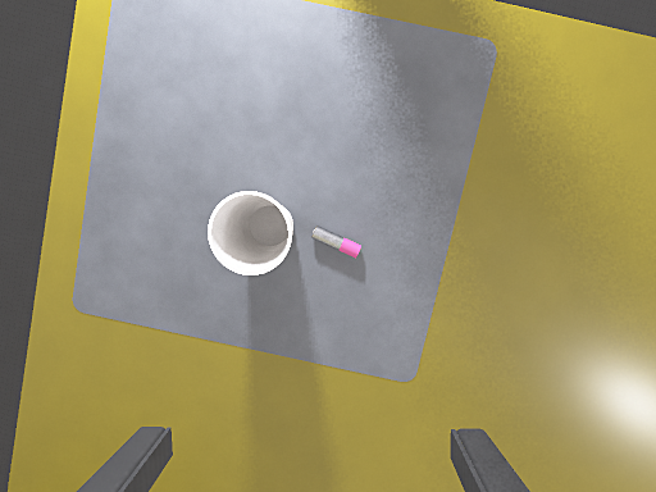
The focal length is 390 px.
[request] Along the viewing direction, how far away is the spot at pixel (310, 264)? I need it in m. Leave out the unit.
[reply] 0.413
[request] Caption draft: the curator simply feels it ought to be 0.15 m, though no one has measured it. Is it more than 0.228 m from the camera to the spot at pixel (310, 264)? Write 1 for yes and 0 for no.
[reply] 1
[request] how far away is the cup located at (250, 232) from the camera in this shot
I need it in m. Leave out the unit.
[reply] 0.405
